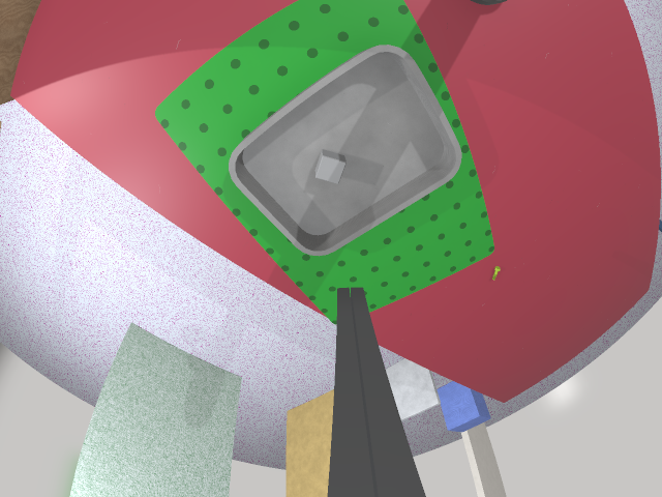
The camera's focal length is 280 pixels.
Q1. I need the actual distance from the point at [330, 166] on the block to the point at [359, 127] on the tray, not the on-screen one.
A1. My estimate is 57 millimeters.

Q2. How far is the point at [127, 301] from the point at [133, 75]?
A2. Roughly 1473 millimeters.

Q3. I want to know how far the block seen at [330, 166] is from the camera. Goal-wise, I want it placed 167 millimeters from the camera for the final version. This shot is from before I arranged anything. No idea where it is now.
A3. Around 298 millimeters.

